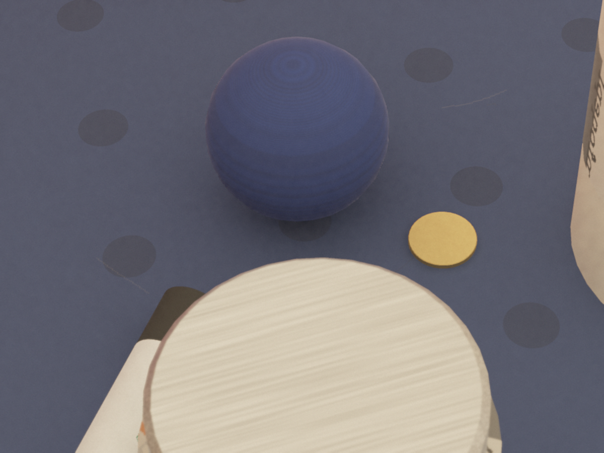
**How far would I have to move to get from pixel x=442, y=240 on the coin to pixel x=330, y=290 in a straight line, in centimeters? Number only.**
14.4

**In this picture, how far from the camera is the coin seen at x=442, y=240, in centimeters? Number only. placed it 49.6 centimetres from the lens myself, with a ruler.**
49.6

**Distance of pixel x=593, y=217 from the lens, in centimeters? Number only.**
46.5

